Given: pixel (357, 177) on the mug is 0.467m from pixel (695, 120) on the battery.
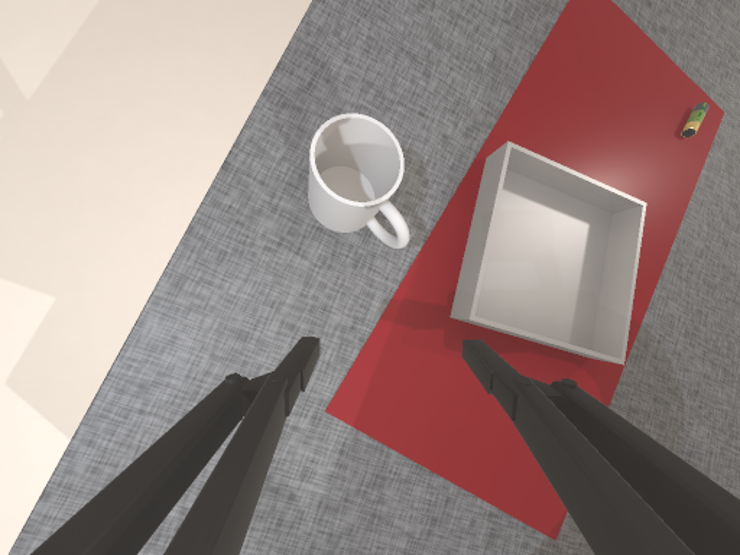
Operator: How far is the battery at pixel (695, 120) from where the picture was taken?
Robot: 0.376m
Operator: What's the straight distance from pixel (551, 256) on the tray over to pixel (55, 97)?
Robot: 1.256m
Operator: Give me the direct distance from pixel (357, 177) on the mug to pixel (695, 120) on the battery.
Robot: 0.467m
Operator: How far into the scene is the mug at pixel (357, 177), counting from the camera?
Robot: 0.275m
